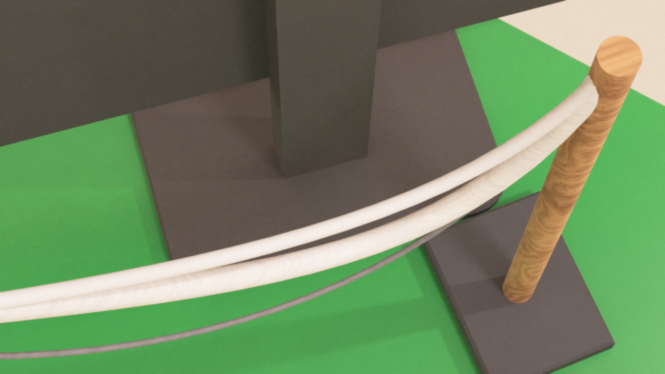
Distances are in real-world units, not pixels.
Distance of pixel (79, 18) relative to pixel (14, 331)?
around 25.8 cm
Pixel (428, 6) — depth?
around 84.1 cm
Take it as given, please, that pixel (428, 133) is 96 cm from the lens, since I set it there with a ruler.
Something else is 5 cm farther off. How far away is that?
101 cm
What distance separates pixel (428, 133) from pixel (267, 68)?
around 14.8 cm
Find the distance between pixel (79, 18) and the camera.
around 74.1 cm
